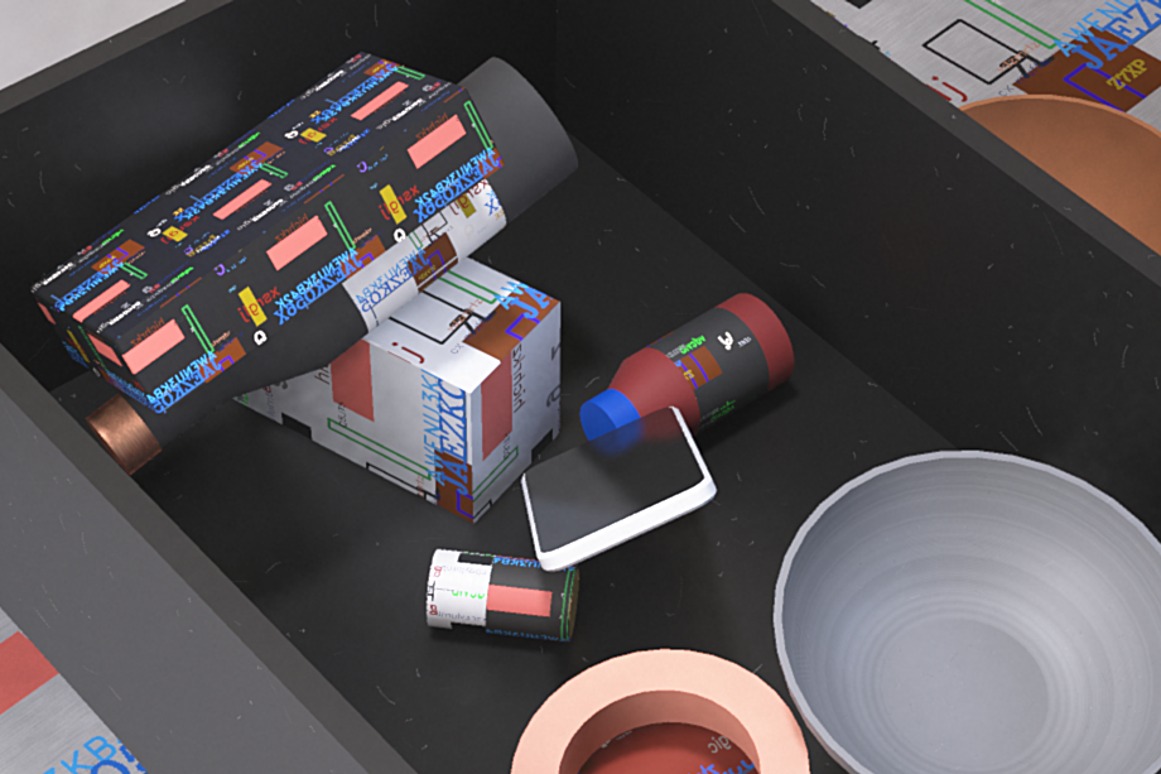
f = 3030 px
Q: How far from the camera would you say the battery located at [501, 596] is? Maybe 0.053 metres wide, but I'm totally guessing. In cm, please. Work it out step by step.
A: Actual size ≈ 3.2 cm
Edge pixels: (498, 632), (506, 557)
Size in the image = √((506 - 498)² + (632 - 557)²) = 75 px
Depth = focal length × actual size / size in the image = 3030 × 3.2 / 75 = 129.3 cm
